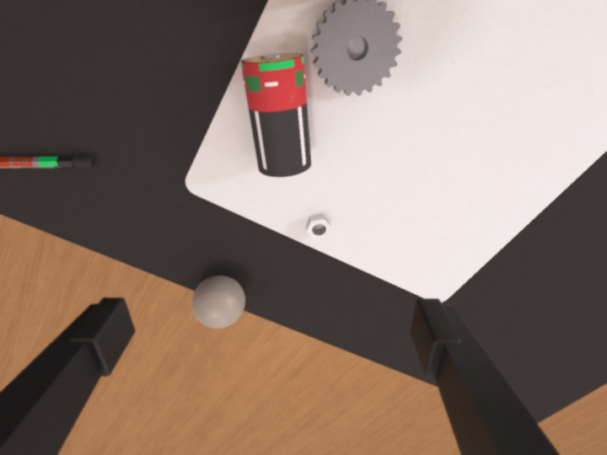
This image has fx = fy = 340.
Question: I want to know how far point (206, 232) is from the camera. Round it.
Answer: I'd say 25 cm.

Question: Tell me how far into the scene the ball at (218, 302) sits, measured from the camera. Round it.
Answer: I'd estimate 25 cm.

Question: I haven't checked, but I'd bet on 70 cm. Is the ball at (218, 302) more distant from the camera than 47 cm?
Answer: nope

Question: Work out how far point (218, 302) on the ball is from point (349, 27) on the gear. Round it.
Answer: Roughly 19 cm.

